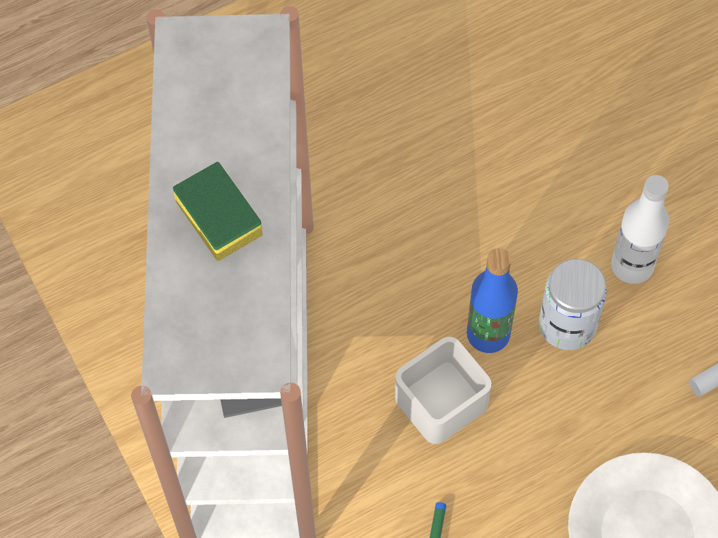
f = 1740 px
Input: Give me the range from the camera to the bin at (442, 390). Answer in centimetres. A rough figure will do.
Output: 235 cm
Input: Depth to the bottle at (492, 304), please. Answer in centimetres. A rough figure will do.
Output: 224 cm
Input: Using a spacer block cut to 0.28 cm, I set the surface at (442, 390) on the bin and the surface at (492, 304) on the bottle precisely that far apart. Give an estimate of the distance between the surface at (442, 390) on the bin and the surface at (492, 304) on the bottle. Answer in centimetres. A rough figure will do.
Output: It looks closer to 17 cm, so I'd double-check that 0.28 cm.
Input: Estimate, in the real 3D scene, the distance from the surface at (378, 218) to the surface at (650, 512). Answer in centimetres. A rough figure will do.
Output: 56 cm
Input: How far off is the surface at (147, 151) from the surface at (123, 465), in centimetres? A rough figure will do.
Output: 79 cm
